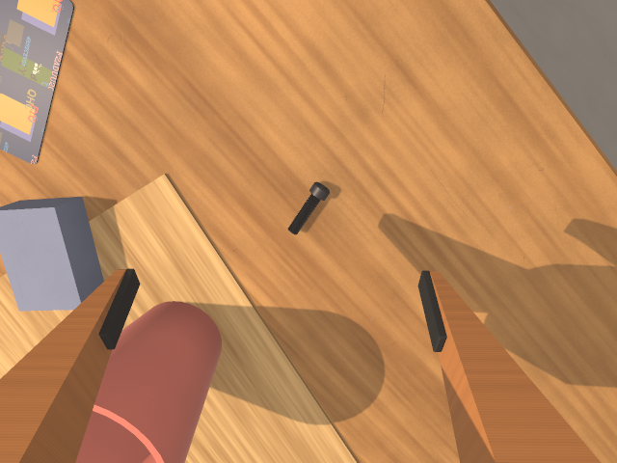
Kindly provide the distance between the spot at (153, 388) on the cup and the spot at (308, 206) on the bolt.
About 4.2 inches
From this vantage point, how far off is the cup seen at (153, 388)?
About 6.8 inches
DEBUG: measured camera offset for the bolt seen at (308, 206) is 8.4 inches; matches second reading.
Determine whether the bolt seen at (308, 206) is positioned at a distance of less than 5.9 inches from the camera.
No
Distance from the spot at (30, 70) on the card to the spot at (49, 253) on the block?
About 3.6 inches
